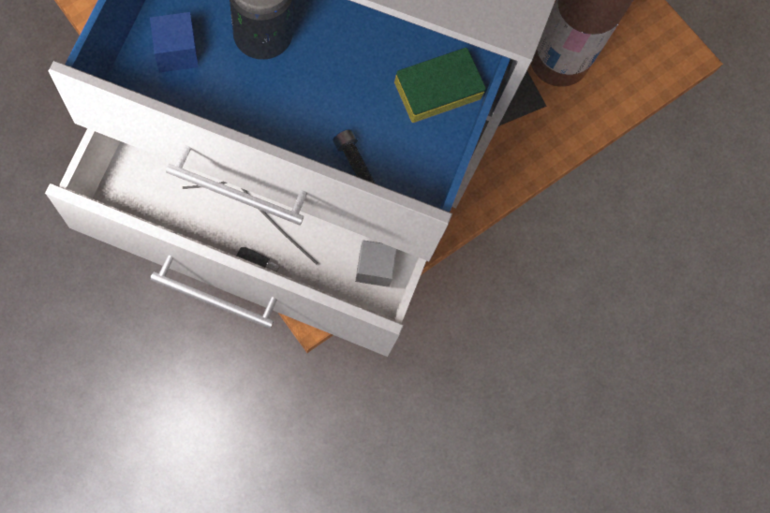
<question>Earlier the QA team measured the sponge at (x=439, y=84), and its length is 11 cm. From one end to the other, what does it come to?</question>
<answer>11 cm</answer>
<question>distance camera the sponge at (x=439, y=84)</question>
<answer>131.2 cm</answer>
